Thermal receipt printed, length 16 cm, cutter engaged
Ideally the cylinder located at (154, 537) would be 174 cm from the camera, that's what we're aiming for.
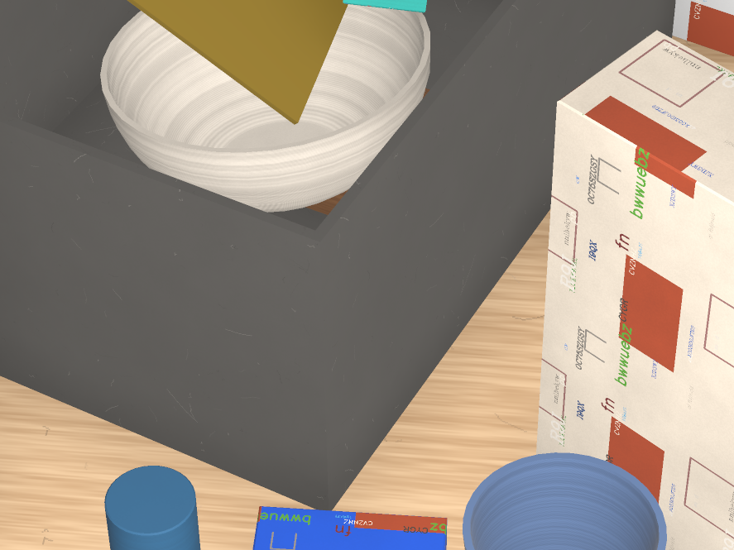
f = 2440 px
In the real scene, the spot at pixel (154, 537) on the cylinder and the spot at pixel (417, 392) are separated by 19 cm, point to point.
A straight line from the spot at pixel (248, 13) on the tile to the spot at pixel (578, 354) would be 24 cm long.
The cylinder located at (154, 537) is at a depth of 100 cm.
